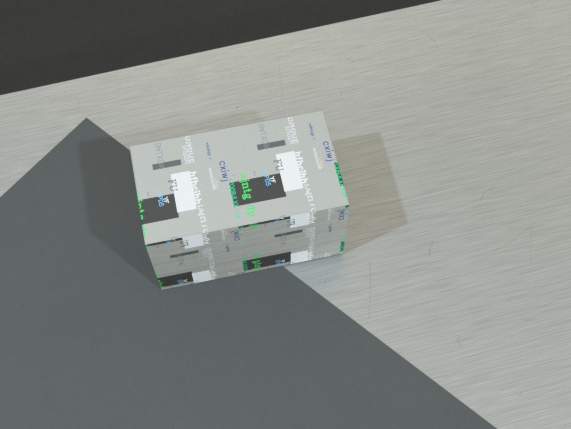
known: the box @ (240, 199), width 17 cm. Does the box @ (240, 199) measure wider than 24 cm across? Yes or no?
no

